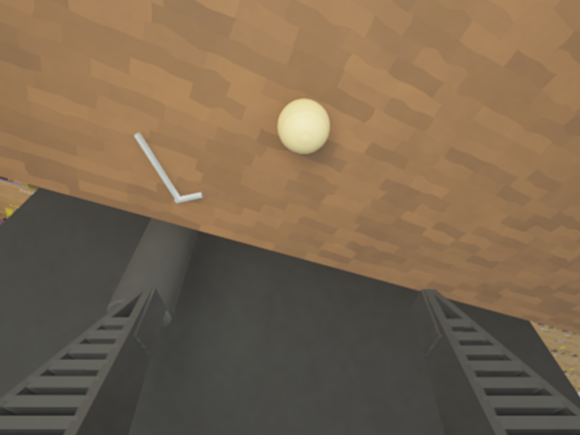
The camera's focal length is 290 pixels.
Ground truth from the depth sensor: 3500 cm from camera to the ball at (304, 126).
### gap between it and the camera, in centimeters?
That 3500 cm doesn't fit this picture. I'd estimate 22.2 cm.

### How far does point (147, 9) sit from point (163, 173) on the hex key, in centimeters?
Around 13.3 cm, point to point.

